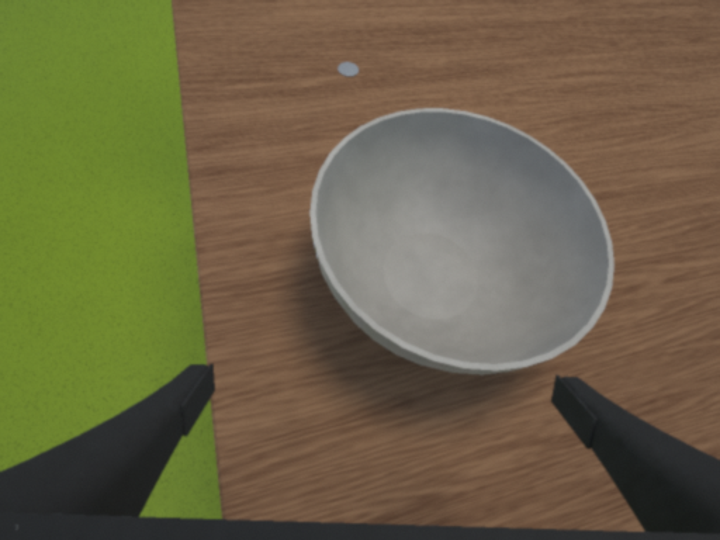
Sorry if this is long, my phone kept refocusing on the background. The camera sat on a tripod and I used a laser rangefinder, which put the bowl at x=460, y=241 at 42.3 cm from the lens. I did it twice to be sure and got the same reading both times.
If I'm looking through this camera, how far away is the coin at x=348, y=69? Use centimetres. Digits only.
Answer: 53.4
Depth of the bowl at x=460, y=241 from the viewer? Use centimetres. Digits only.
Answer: 42.3
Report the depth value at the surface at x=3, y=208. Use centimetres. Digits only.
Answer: 145.4
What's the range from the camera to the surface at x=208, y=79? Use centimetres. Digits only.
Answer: 49.9
